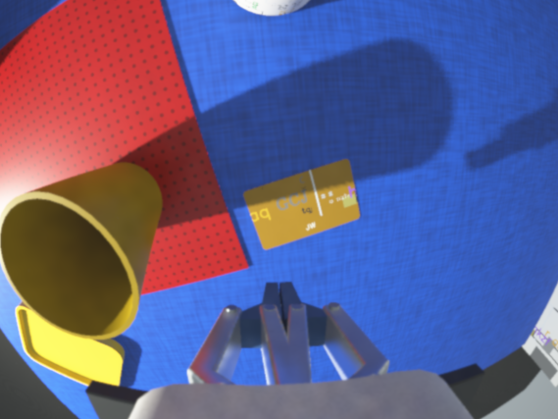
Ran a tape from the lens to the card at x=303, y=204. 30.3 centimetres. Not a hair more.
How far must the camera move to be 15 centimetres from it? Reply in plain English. That would be 15.3 centimetres.
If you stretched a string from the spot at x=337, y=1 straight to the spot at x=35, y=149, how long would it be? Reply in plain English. 36.2 centimetres
